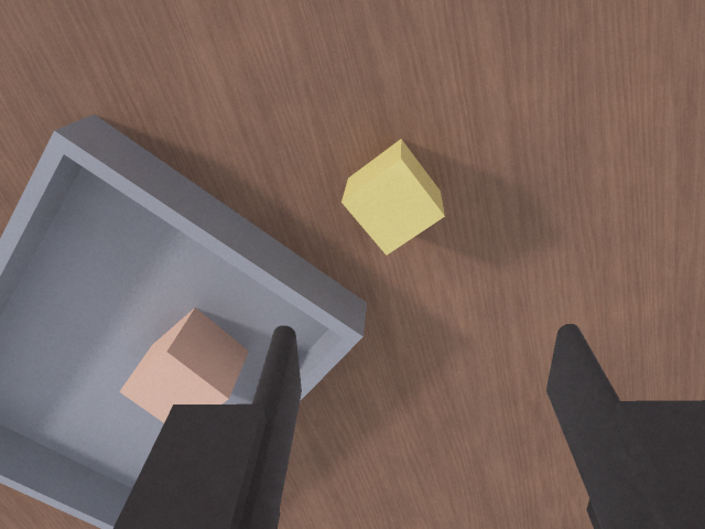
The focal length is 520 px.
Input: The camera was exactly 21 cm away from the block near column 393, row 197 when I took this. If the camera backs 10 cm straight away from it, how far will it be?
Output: 31 cm
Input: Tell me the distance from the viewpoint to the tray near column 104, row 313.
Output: 28.4 cm
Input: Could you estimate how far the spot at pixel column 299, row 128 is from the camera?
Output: 23.1 cm
